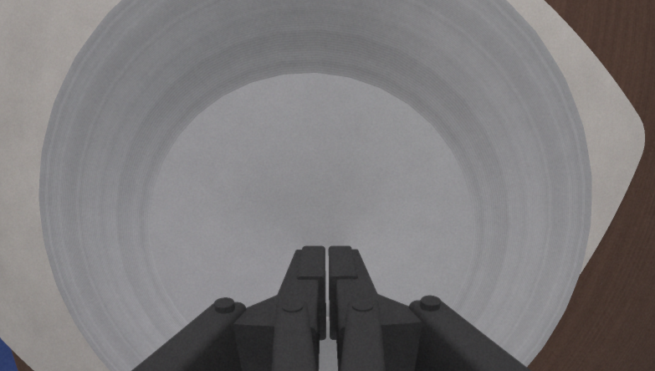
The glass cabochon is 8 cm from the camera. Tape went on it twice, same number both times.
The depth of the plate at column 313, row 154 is 12 cm.
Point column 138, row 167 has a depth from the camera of 11.7 cm.
